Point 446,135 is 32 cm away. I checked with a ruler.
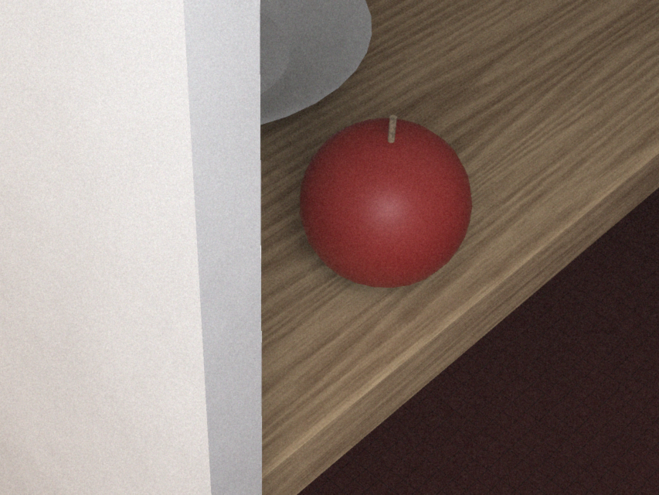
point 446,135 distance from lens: 32 cm
